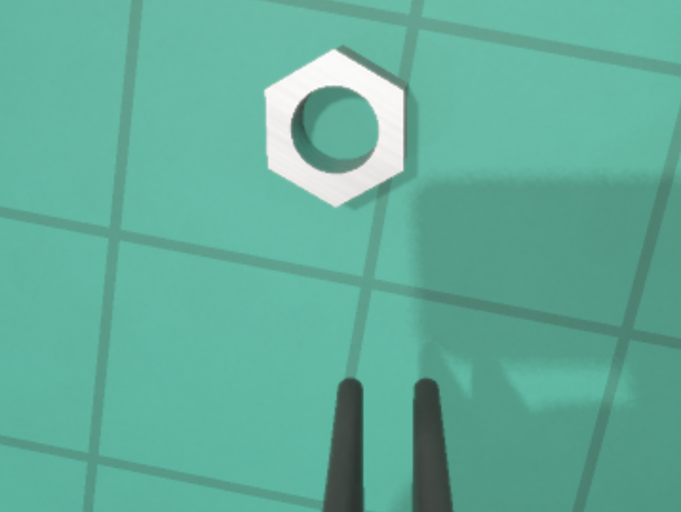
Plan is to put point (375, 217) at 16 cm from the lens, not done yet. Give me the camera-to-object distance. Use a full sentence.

Point (375, 217) has a depth from the camera of 17.1 cm.

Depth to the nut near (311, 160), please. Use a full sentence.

Relative to the camera, the nut near (311, 160) sits at a depth of 15.8 cm.

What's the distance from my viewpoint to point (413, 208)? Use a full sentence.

The distance between the lens and point (413, 208) is 16.9 cm.

